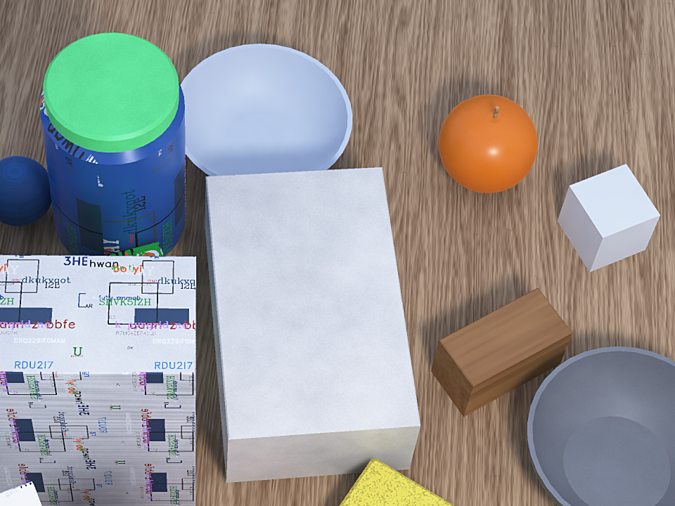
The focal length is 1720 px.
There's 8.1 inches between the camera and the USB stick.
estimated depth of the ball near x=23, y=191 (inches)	40.2
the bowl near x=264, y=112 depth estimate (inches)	43.6
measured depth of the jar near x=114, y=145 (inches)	36.5
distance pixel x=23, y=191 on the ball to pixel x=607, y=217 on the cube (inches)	13.8
